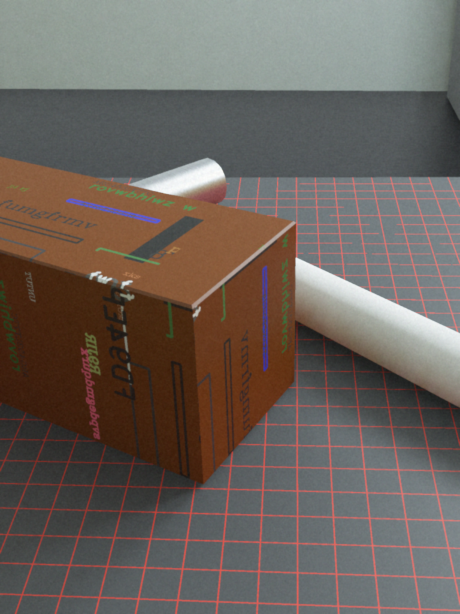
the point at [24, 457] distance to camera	11.7 inches
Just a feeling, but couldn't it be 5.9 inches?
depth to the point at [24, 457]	11.7 inches
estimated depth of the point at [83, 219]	11.8 inches
